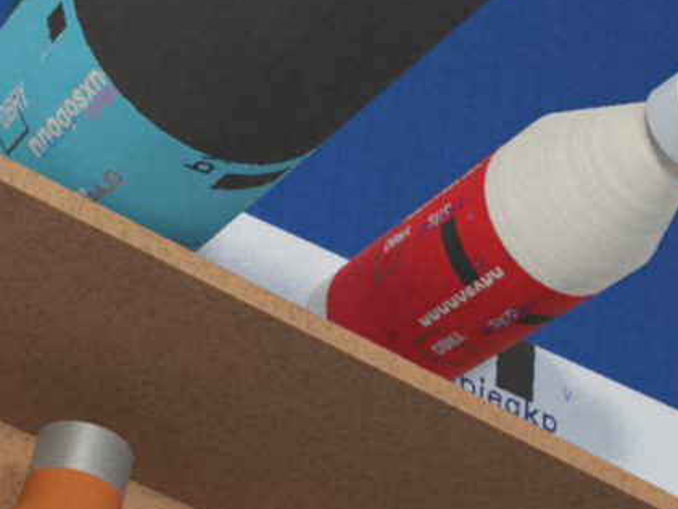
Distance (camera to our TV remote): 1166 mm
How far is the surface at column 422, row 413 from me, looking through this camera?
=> ~529 mm
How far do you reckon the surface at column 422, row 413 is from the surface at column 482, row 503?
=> ~54 mm
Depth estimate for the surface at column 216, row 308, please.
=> ~500 mm
